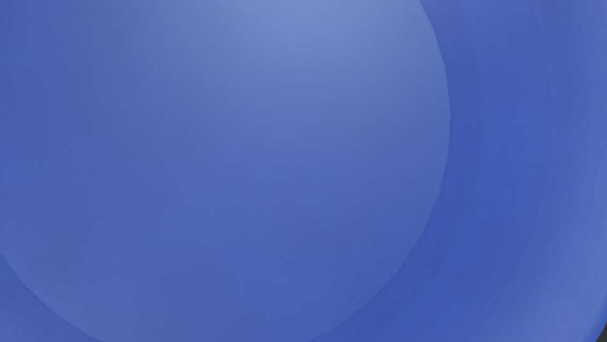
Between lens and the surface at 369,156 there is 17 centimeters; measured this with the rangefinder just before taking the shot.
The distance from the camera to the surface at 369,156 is 17 centimeters.
